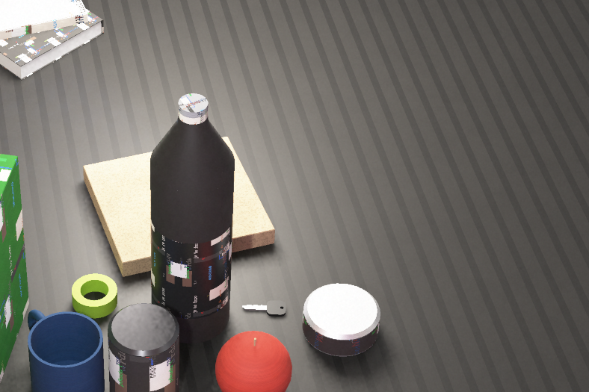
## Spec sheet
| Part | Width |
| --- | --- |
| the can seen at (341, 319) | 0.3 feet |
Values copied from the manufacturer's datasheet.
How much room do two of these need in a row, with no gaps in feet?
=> 0.6 feet
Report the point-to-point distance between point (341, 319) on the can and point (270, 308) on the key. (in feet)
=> 0.3 feet
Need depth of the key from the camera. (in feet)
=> 6.9 feet
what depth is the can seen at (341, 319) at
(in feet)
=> 6.7 feet
